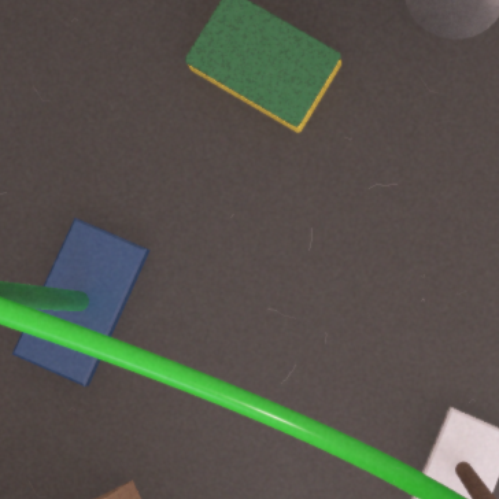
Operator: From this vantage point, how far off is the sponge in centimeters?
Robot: 71.5cm
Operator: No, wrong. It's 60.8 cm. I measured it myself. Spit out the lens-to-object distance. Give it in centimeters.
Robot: 60.8cm
